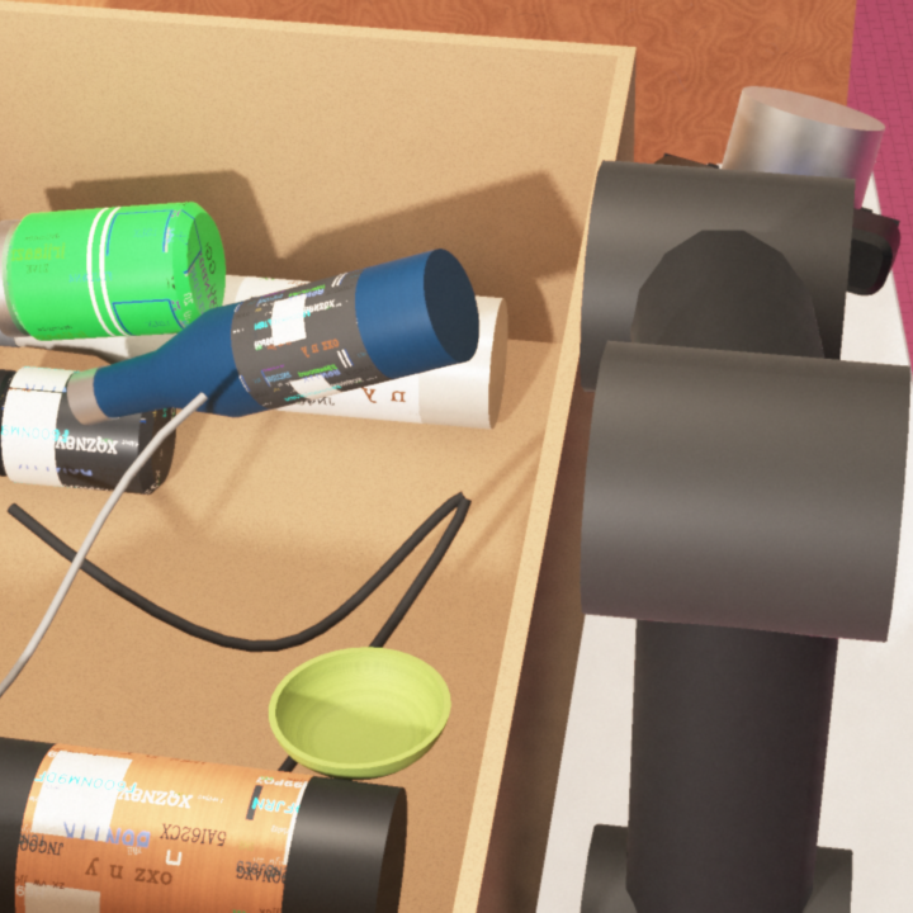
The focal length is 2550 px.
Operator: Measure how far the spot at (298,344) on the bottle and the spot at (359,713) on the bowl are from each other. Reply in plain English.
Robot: I'd say 0.226 meters.
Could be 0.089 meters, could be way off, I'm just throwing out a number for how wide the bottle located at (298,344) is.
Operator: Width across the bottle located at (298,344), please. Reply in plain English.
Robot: Just about 0.059 meters.
